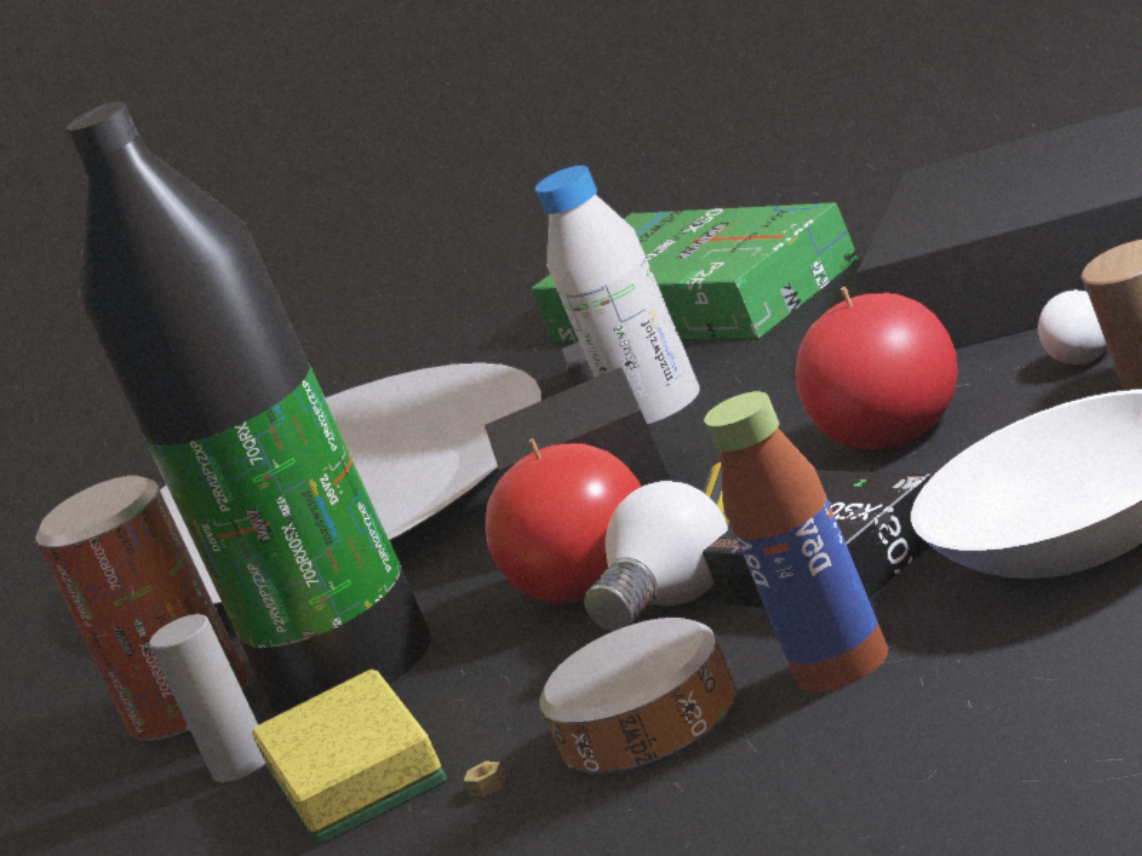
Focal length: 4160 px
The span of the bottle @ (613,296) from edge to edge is 5 centimeters.
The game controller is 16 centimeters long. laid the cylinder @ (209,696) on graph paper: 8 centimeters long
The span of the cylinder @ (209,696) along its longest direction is 8 centimeters.
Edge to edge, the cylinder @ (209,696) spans 3 centimeters.
